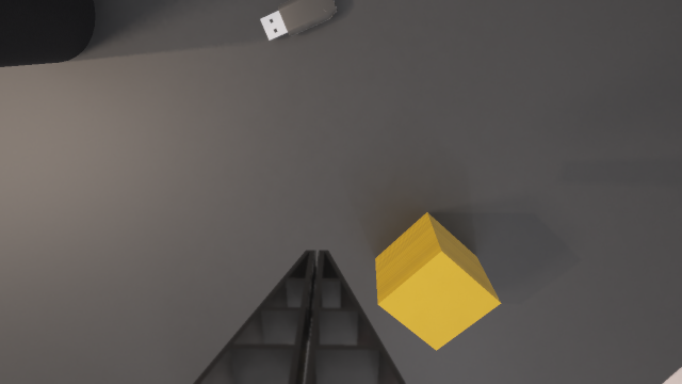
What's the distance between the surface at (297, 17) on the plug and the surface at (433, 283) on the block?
roughly 6.5 inches
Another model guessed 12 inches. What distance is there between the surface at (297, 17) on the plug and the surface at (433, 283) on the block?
roughly 6.5 inches
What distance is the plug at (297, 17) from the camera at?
roughly 8.1 inches
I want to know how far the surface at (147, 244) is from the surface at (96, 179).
roughly 2.2 inches
